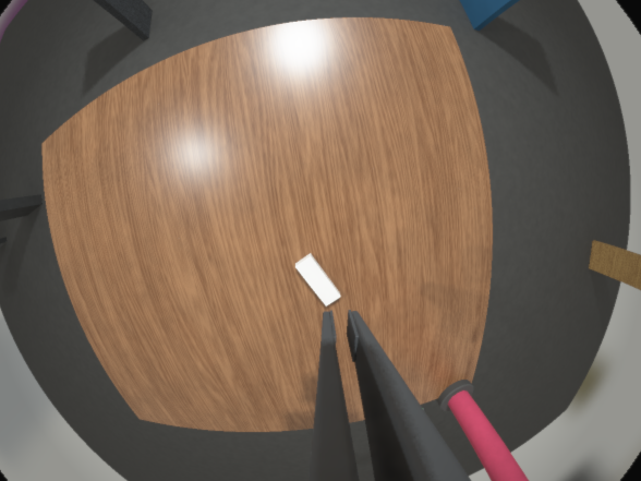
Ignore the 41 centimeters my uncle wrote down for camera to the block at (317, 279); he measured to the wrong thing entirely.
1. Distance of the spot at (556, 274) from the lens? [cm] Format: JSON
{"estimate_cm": 126.1}
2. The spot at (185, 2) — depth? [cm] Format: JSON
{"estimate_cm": 74.3}
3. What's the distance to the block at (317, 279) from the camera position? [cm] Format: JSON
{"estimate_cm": 31.9}
